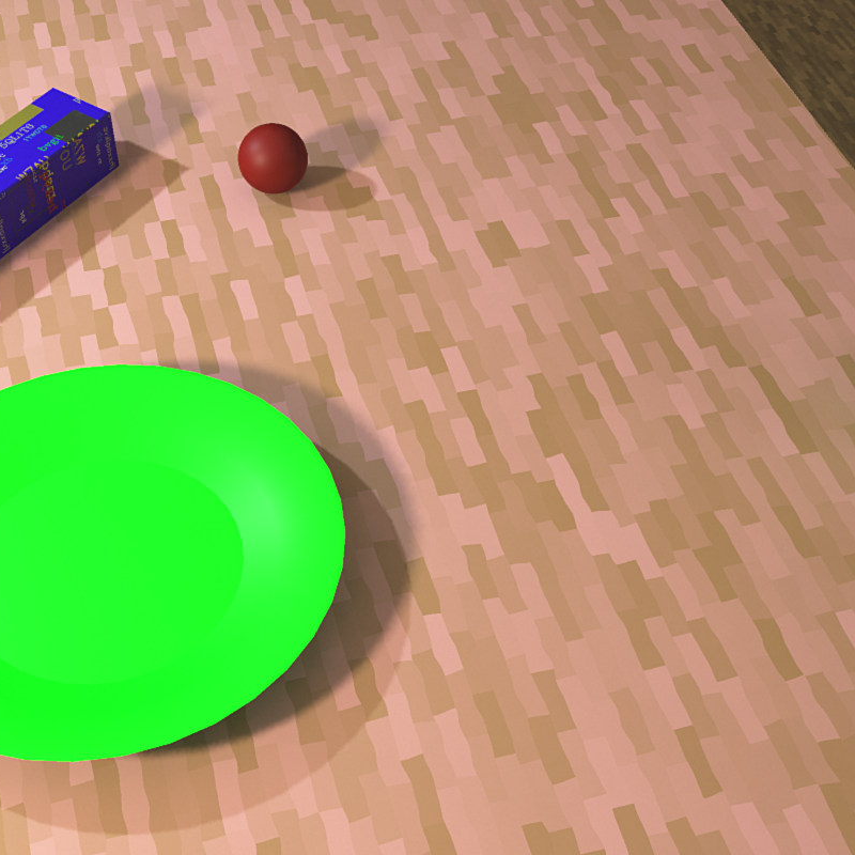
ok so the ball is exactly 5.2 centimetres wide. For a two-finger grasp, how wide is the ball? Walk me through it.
True size = 5.2 cm (given)
There's nothing to calculate: the width is 5.2 cm.
